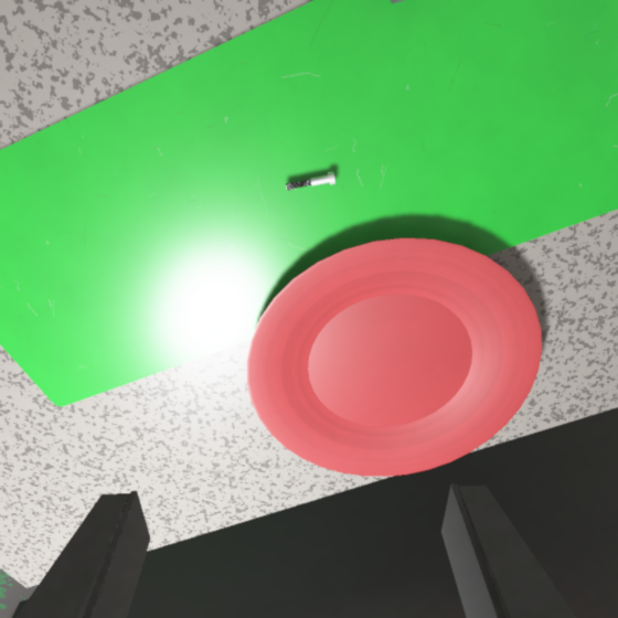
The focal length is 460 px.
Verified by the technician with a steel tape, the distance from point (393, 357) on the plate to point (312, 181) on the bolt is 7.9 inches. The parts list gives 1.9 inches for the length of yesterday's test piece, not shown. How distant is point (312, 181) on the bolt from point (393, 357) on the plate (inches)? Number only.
7.9
